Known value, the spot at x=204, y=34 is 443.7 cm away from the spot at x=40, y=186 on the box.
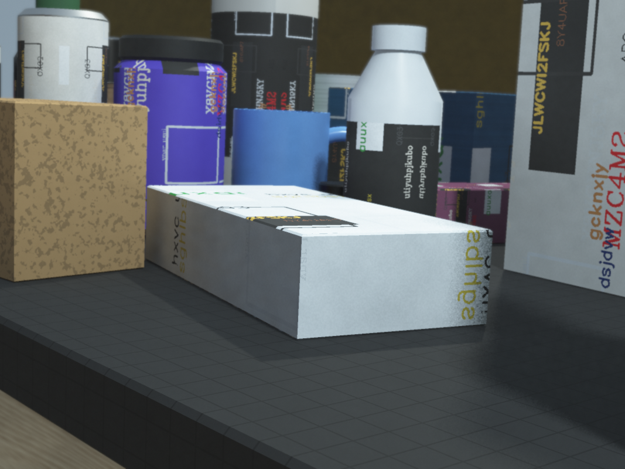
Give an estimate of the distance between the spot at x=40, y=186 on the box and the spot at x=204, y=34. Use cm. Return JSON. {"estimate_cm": 443.7}
